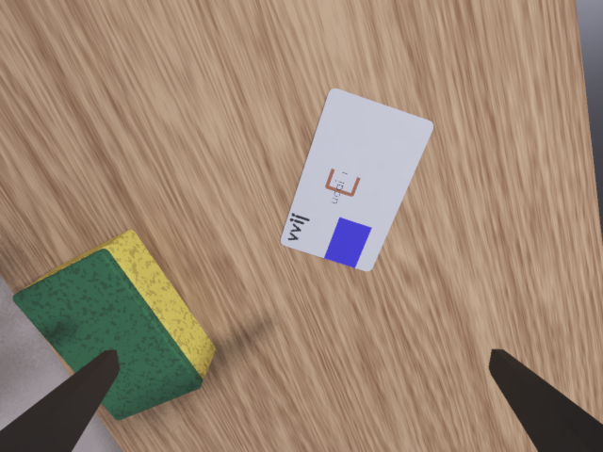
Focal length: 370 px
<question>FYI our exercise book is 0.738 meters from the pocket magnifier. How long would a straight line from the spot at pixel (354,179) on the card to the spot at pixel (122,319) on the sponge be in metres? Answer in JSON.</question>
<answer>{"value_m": 0.138}</answer>
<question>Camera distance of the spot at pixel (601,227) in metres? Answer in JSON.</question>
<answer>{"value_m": 0.195}</answer>
